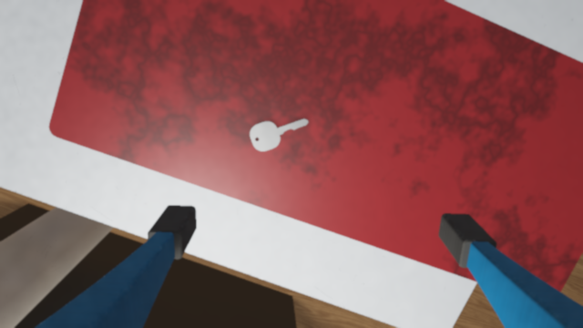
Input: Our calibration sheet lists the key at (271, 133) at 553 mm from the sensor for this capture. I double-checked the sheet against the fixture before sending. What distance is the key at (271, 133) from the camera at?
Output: 553 mm.
